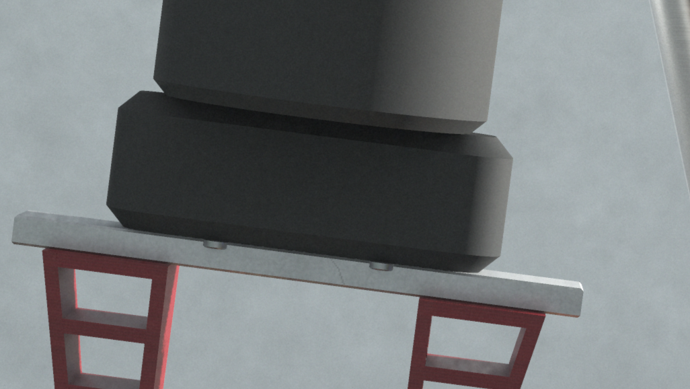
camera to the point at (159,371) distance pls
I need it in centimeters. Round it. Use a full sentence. The camera is separated from the point at (159,371) by 77 cm.
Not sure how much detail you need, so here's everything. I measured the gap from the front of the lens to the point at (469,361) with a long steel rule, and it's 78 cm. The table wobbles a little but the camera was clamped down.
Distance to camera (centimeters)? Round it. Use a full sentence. Relative to the camera, the point at (469,361) sits at a depth of 78 cm.
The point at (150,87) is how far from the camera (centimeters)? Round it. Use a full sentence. Relative to the camera, the point at (150,87) sits at a depth of 353 cm.
